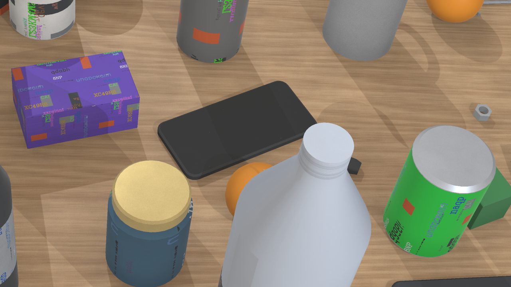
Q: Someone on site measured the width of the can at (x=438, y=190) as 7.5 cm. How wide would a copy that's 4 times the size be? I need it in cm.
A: 30
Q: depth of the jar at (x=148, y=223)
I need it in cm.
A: 80.8
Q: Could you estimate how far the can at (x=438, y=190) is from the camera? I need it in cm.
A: 87.1
